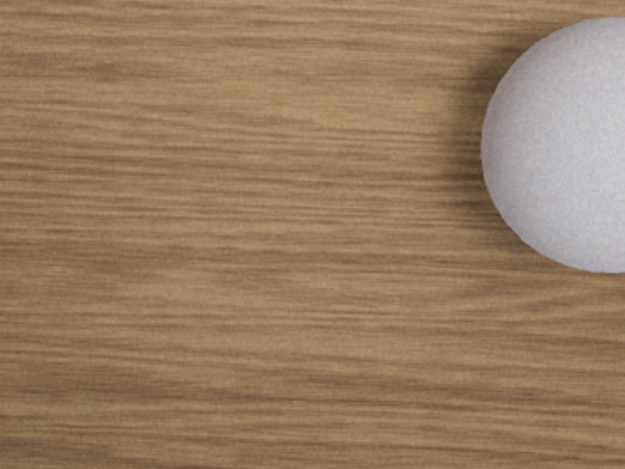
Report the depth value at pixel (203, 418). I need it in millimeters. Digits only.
278
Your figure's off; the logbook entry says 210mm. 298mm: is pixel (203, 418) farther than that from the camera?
nope
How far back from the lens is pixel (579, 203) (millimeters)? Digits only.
170
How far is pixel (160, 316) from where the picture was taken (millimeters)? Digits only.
206
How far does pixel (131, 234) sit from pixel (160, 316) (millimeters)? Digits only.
16
